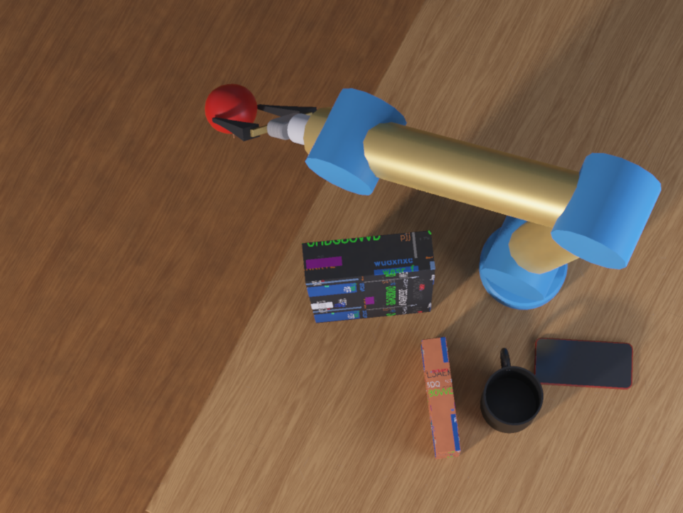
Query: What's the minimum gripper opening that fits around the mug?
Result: That'd be about 0.3ft.
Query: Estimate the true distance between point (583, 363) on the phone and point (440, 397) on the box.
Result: I get 0.8ft.
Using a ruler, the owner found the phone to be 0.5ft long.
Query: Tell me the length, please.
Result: 0.5ft end to end.
